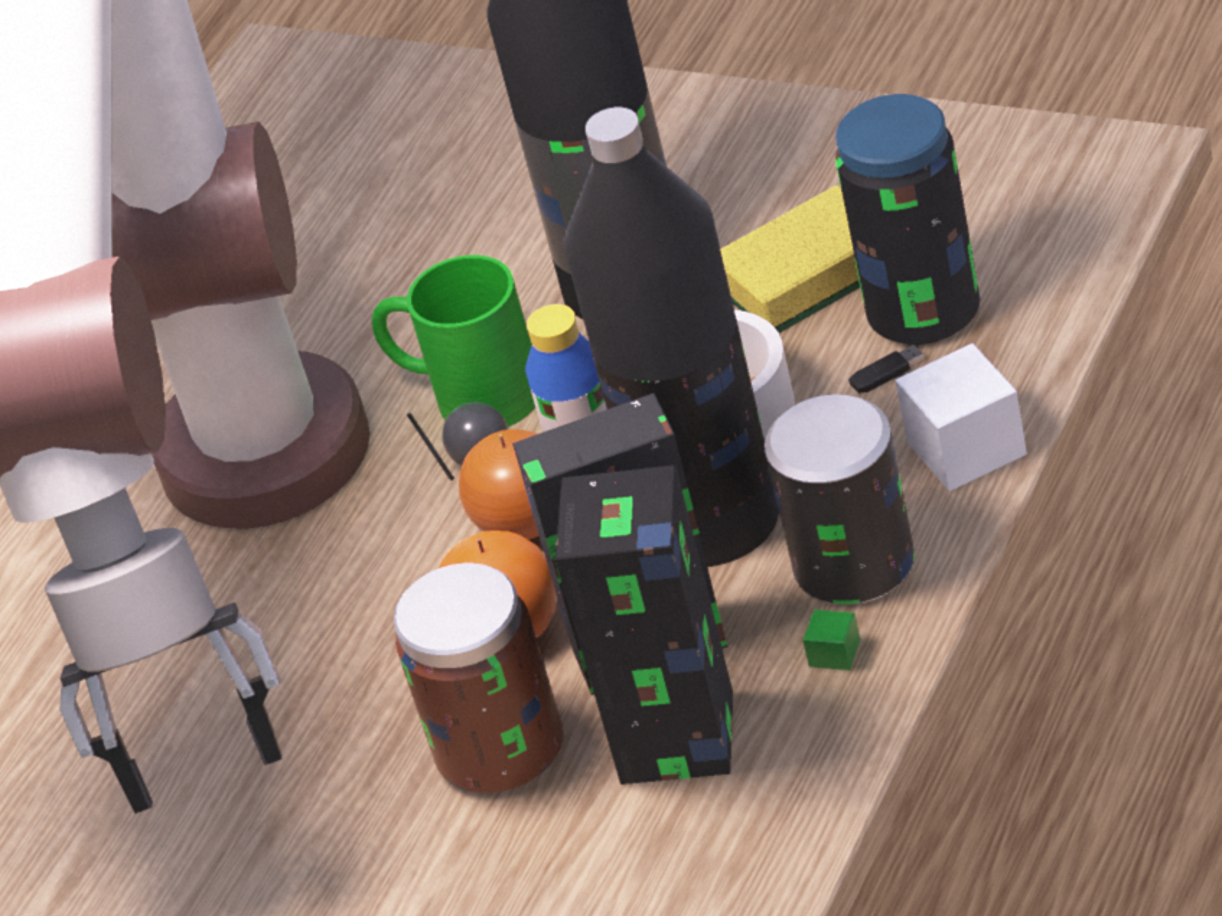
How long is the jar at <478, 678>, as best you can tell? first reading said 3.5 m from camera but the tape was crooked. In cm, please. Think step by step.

Distance ≈ 214.7 cm
Endpoints: (441, 567), (514, 786)
Span in pixels = √((514 − 441)² + (786 − 567)²) = 231 px
Focal length ≈ 3720 px
Physical span = distance × span in pixels / focal length = 214.7 × 231 / 3720 = 13.3 cm
